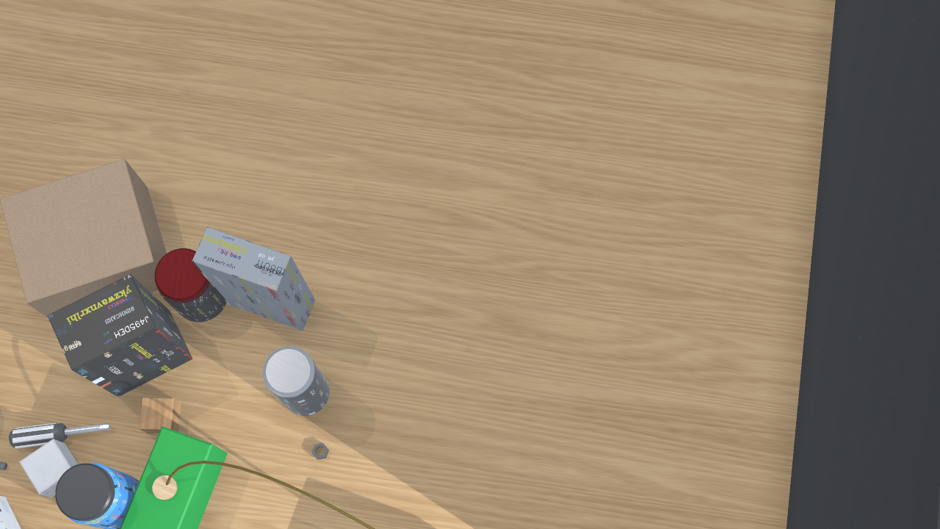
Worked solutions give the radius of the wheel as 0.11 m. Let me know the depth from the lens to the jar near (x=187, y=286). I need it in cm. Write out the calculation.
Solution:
Real span: about 4.7 cm
Edges: (166, 300), (204, 277)
Apparent span = sqrt((204 - 166)^2 + (300 - 277)^2) = 44 px
Focal length: about 1260 px
Depth = focal length * real span / apparent span = 1260 * 4.7 / 44 = 134.6 cm
